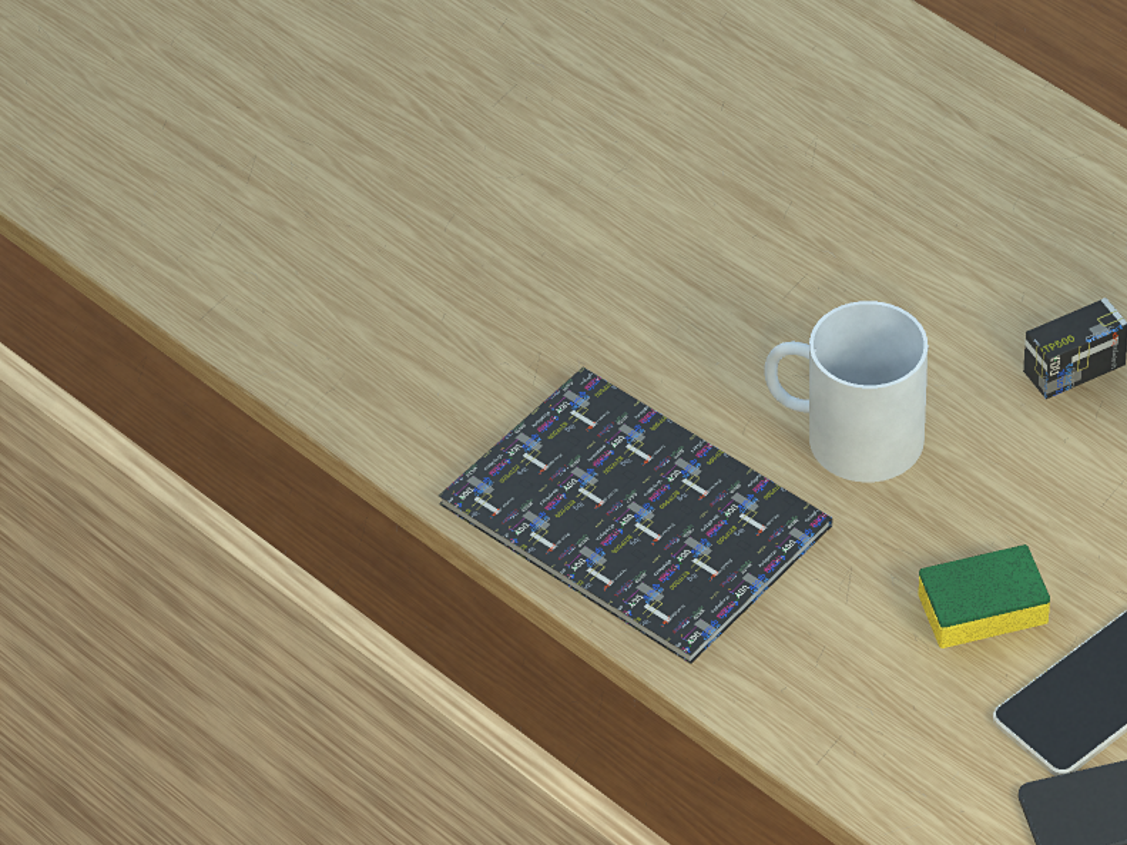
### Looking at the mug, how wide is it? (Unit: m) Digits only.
0.11

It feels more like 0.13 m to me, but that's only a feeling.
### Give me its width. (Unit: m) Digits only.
0.11

